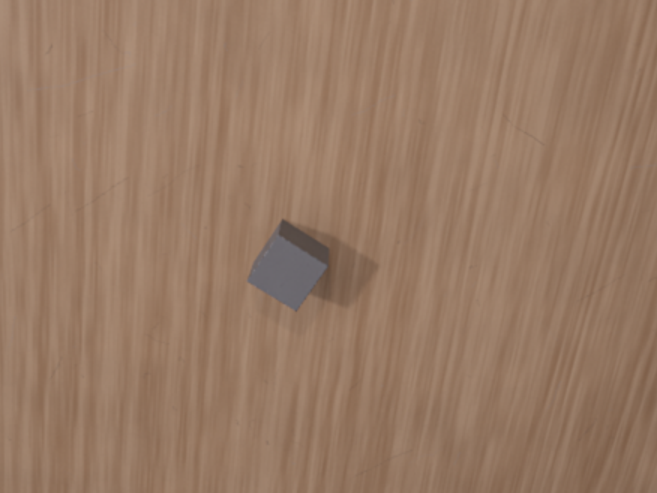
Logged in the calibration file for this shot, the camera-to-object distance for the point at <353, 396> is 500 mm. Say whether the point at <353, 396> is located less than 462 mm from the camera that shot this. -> no
